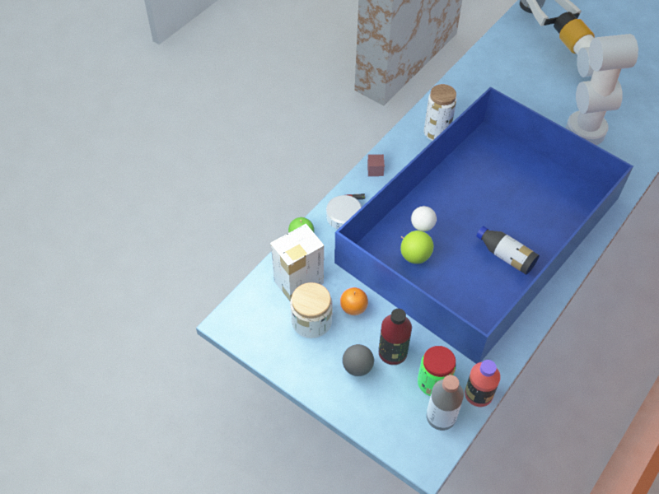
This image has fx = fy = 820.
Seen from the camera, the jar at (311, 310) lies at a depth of 5.6 feet.
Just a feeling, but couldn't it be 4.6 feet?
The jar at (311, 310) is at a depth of 5.6 feet.
